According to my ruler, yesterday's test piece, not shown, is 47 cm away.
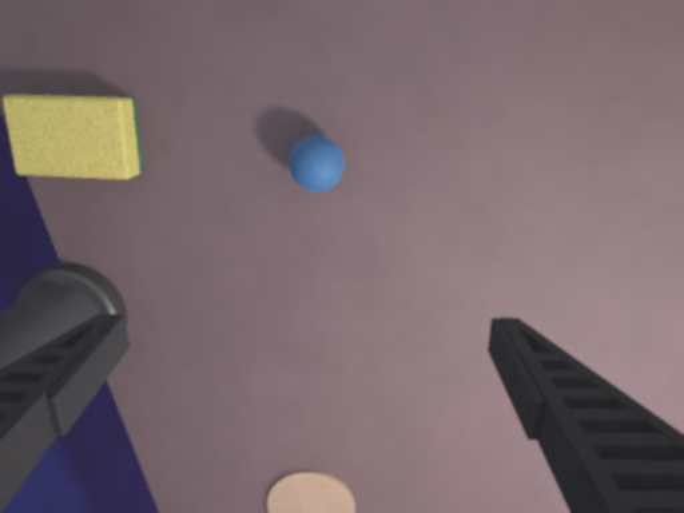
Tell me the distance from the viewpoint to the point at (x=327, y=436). 48.8 cm
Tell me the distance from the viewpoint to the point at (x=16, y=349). 34.9 cm
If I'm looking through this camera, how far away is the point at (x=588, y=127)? 38 cm
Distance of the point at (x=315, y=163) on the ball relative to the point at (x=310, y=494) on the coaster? 32.6 cm
